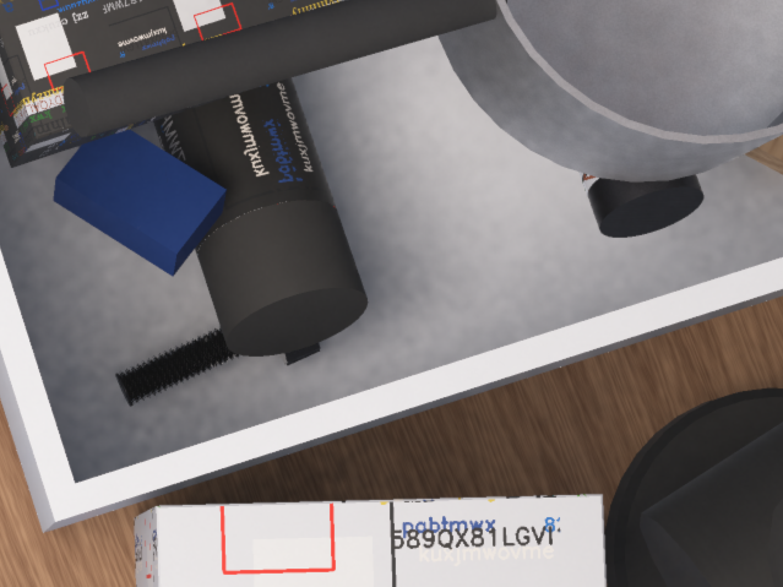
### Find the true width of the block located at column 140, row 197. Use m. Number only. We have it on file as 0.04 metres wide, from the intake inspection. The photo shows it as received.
0.04

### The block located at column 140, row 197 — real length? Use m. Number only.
0.06

